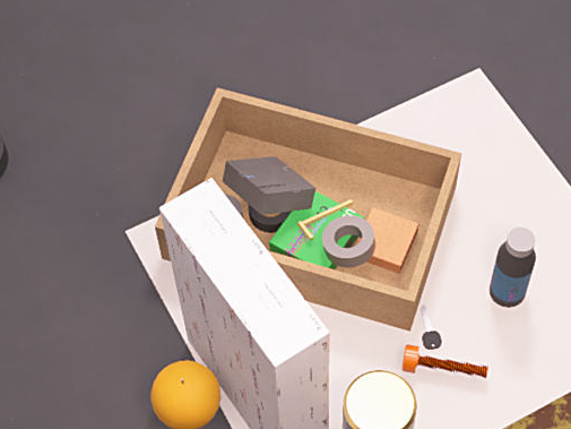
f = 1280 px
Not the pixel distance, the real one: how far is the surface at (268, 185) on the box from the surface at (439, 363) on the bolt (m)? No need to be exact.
My estimate is 0.27 m.
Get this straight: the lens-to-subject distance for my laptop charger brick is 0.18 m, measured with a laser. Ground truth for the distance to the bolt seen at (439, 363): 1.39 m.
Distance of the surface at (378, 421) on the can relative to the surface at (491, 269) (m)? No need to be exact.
Straight line: 0.29 m.
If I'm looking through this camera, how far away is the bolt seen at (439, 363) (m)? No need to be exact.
It's 1.39 m.
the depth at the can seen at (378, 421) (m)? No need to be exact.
The camera is 1.26 m from the can seen at (378, 421).
